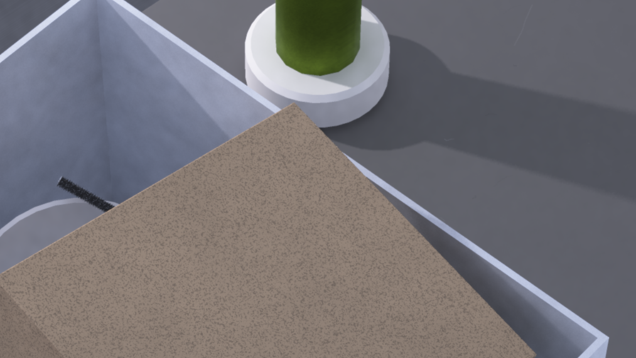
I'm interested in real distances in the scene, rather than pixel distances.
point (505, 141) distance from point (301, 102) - 0.15 m
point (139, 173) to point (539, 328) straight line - 0.35 m
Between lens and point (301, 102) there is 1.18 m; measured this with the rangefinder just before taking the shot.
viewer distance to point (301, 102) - 1.18 m
